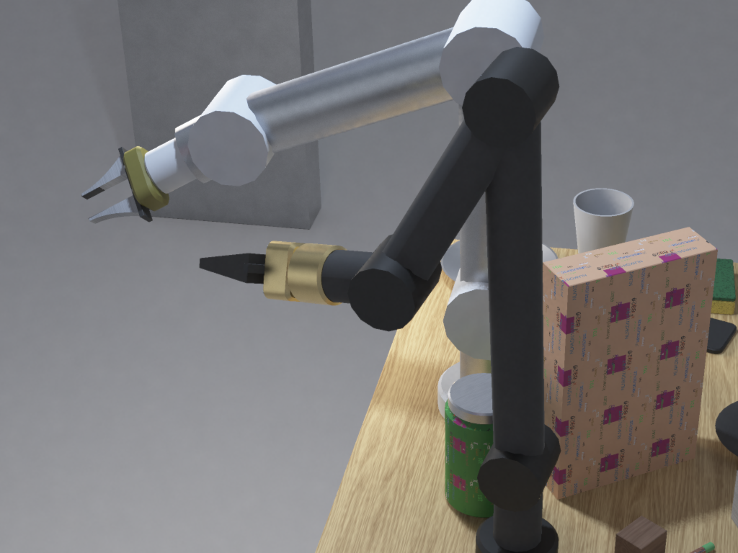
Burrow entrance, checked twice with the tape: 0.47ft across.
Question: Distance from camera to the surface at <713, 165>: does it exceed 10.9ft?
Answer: Yes.

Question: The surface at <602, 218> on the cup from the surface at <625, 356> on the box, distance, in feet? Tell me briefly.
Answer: Straight line: 1.5ft.

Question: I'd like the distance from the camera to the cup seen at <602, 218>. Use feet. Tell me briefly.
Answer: The depth is 6.6ft.

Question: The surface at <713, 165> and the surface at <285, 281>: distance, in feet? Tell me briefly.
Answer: It's about 10.3ft.

